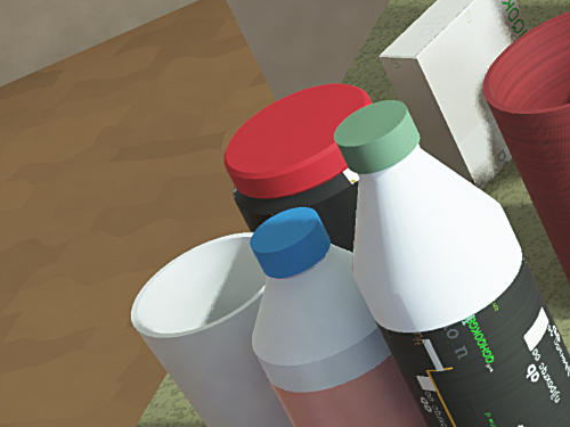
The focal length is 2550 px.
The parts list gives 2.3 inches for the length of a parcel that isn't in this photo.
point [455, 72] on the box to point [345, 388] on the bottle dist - 11 inches
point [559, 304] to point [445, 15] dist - 7 inches
